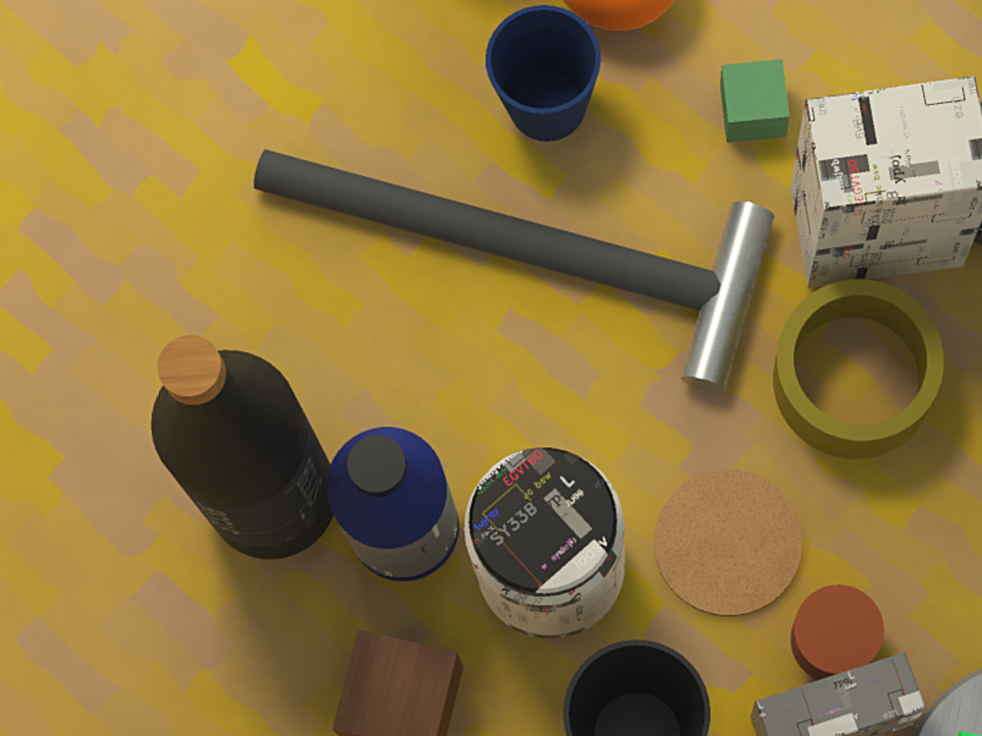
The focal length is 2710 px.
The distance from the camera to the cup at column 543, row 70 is 1.63 meters.
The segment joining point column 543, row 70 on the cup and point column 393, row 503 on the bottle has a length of 0.33 meters.
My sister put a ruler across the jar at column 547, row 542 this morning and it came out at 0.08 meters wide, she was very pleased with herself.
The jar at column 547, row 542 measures 0.08 meters across.
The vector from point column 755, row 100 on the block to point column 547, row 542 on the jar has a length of 0.31 meters.
